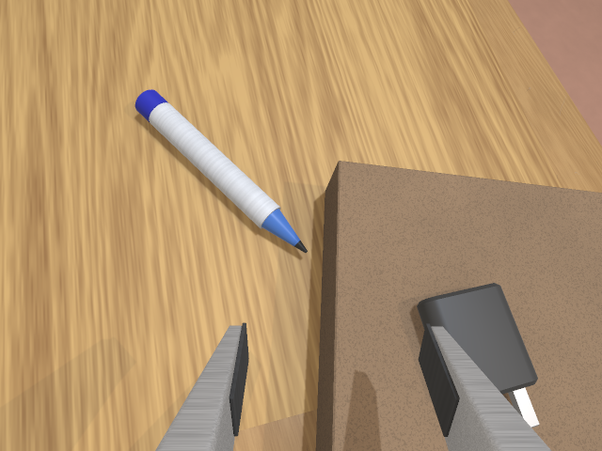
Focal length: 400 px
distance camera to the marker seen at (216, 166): 230 millimetres
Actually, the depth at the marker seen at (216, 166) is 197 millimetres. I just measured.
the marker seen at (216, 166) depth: 197 millimetres
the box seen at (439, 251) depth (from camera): 175 millimetres
